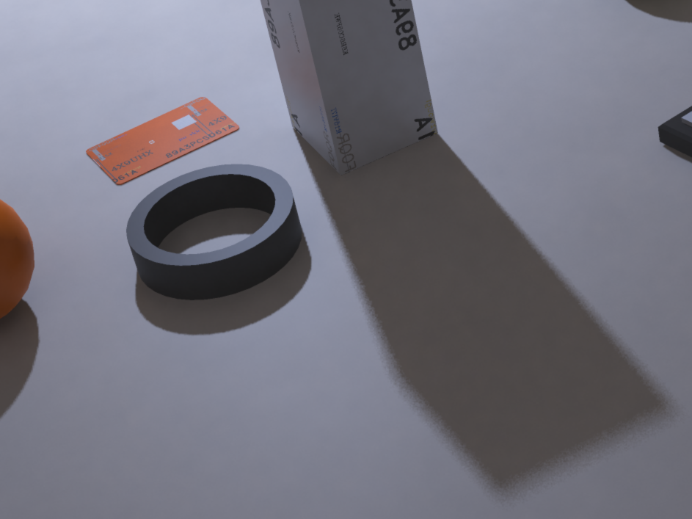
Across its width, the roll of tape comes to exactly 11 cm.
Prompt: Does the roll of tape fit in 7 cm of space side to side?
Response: Nope.

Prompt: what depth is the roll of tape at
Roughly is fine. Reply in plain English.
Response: Measured from the camera, the roll of tape is 120 cm away.

